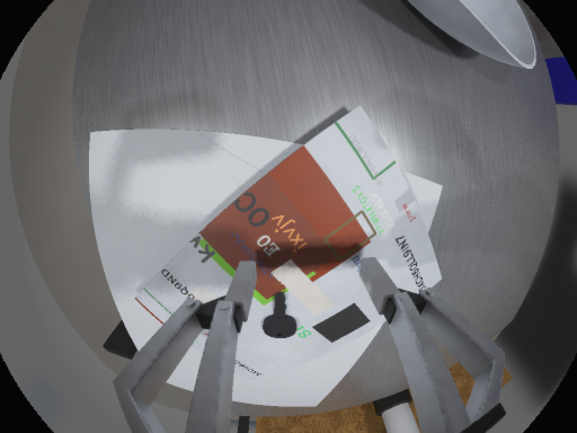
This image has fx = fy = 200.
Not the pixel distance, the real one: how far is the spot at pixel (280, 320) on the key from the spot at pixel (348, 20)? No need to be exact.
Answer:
21 cm.
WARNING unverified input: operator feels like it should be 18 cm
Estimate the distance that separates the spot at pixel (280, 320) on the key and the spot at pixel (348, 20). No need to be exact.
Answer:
21 cm.
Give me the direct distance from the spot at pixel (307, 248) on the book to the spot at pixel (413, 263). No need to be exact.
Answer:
8 cm.
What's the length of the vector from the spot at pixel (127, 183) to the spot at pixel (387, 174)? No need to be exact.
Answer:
17 cm.
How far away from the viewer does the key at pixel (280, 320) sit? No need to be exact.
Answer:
13 cm.
